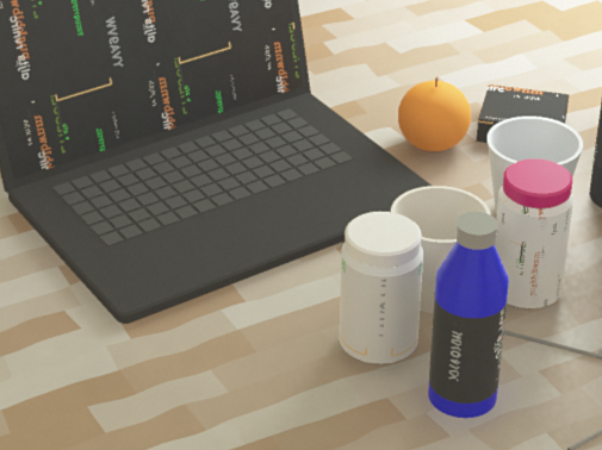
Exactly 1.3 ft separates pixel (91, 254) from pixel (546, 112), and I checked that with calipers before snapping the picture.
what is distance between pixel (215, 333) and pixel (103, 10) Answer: It comes to 0.9 ft.
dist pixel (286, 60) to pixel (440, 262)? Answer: Straight line: 1 ft.
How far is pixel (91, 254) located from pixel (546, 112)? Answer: It comes to 1.3 ft.
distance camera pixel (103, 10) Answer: That's 4 ft.
